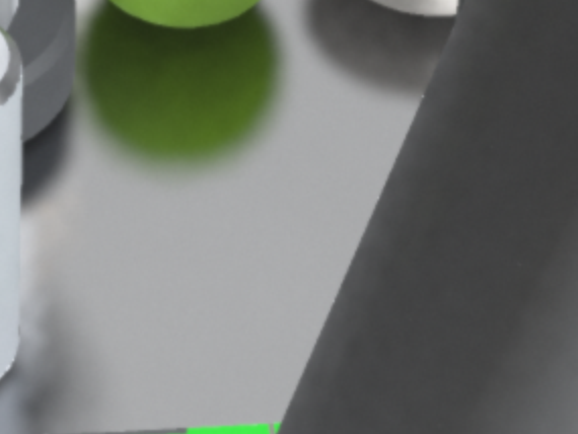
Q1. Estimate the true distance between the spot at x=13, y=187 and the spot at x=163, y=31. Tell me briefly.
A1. The direct distance between the spot at x=13, y=187 and the spot at x=163, y=31 works out to 19.6cm.

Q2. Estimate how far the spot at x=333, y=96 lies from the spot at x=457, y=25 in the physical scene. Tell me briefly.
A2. The distance from the spot at x=457, y=25 to the spot at x=333, y=96 is 59.9cm.

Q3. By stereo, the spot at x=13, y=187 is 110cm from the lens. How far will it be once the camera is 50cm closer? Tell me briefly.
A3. That comes to 60cm.

